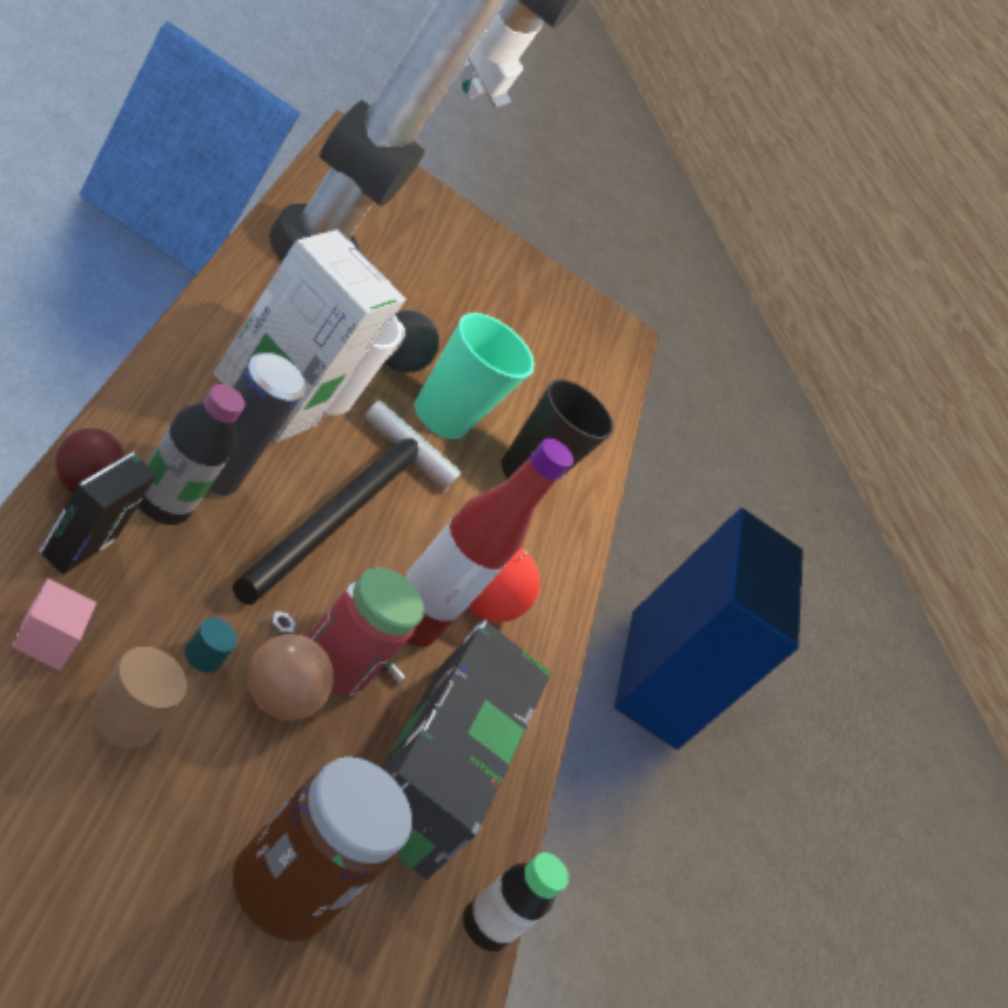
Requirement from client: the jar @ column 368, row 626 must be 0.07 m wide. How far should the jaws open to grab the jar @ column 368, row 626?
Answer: 0.06 m
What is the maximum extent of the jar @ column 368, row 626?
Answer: 0.09 m
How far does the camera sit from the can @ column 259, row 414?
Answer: 1.2 m
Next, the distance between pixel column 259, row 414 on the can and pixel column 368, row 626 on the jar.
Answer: 0.21 m
